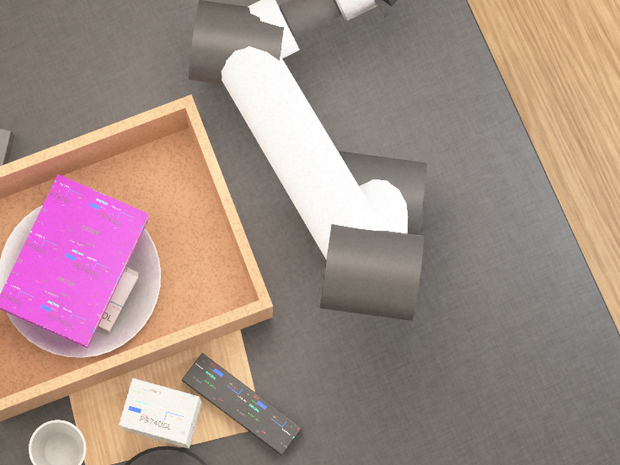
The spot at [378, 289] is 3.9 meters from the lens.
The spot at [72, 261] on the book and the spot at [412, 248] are 0.64 meters apart.
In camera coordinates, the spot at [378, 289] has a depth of 3.9 meters.
